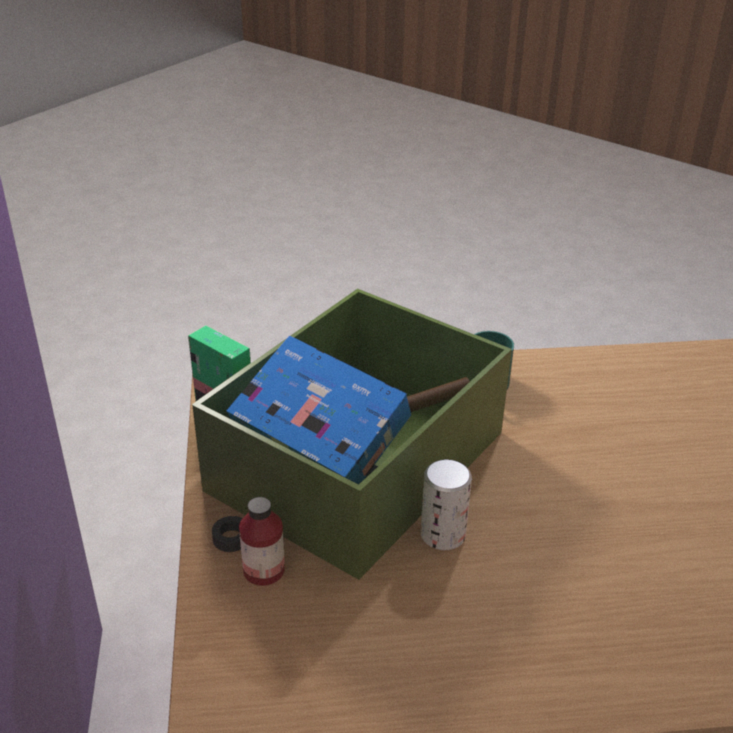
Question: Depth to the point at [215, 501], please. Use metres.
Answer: 1.49 m, roughly.

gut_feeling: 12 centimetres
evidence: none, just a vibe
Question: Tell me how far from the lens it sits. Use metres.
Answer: The depth is 1.49 m.

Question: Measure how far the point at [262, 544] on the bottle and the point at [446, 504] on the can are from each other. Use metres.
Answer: Roughly 0.26 m in a straight line.

